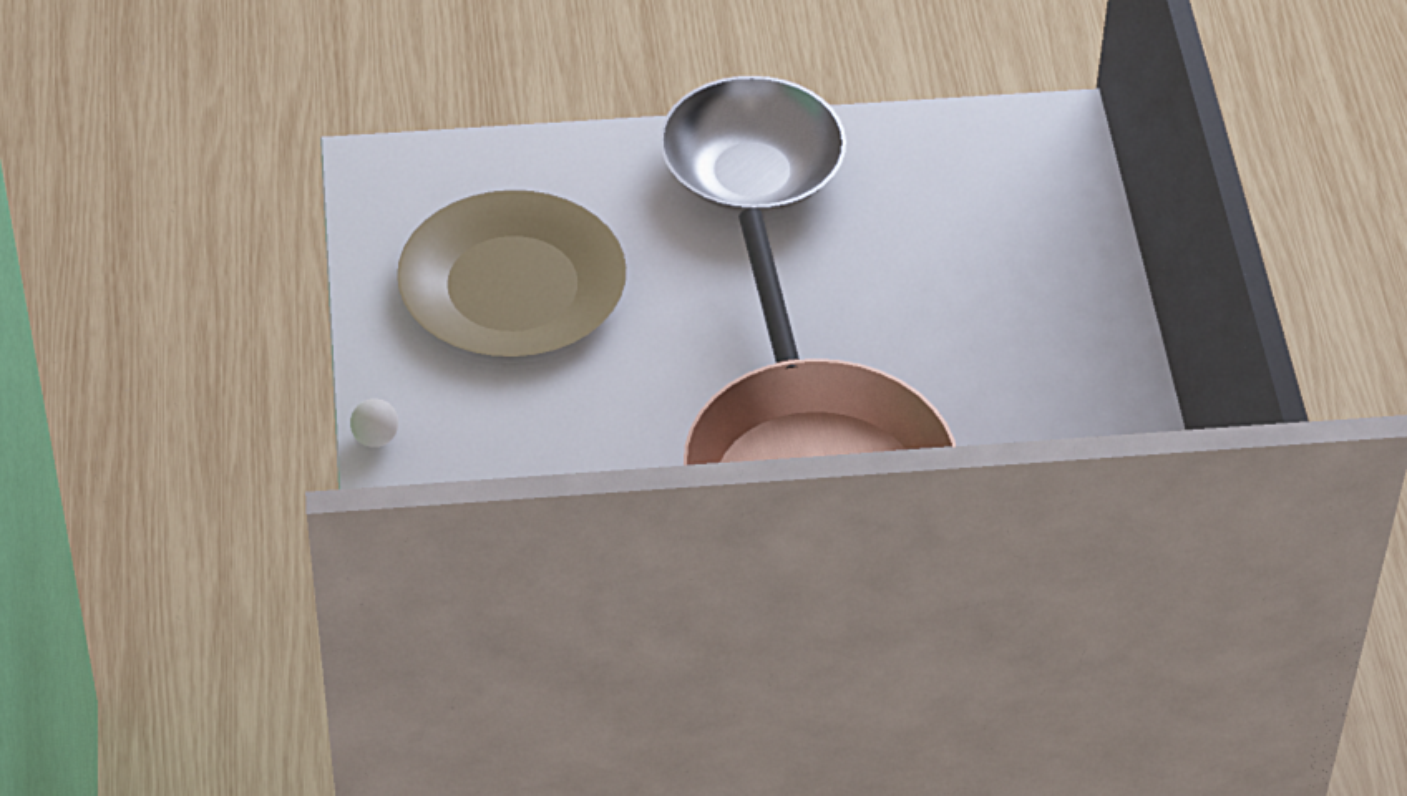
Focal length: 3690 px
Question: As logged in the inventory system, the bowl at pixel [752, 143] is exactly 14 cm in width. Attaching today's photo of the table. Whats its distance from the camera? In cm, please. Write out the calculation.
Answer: Physical size ≈ 14.0 cm (from the question)
Opposite edges: (661, 144), (845, 144)
Size in pixels = 845 - 661 = 184 px
Distance = focal length * physical size / size in pixels = 3690 * 14.0 / 184 = 280.8 cm
